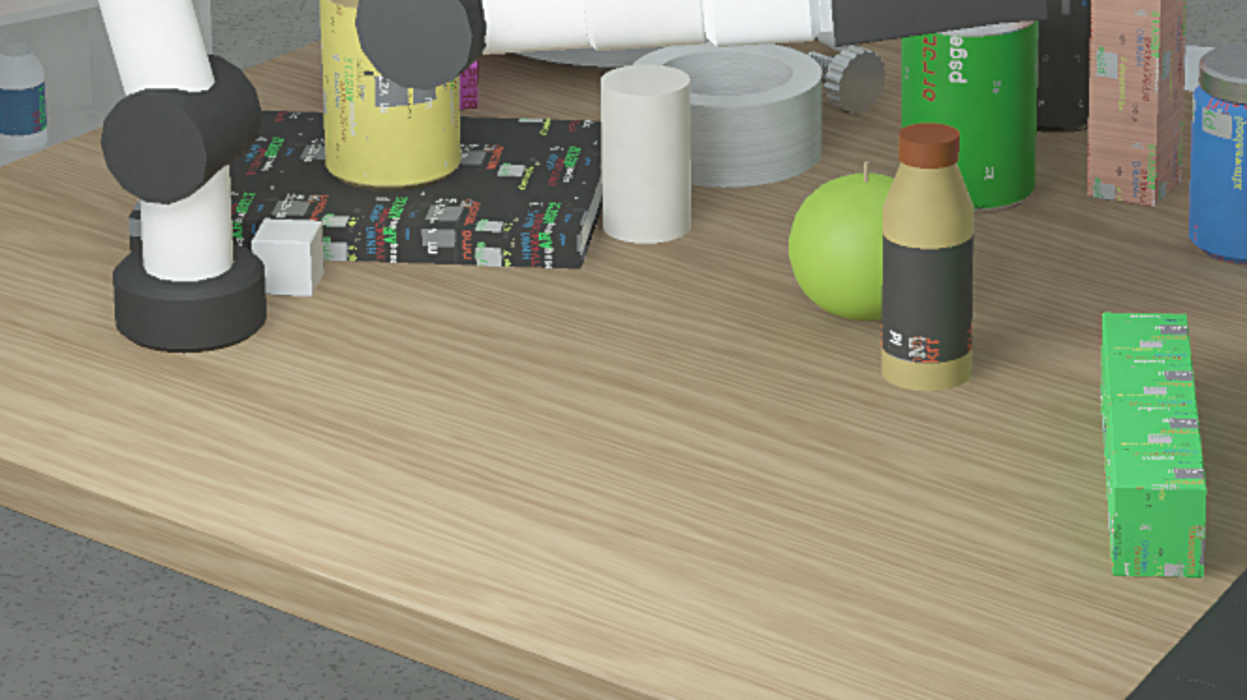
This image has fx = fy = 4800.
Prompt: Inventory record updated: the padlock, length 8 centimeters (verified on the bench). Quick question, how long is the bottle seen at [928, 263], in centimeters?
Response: 13 centimeters

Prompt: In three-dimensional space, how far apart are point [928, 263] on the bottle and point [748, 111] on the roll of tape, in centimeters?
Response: 30 centimeters

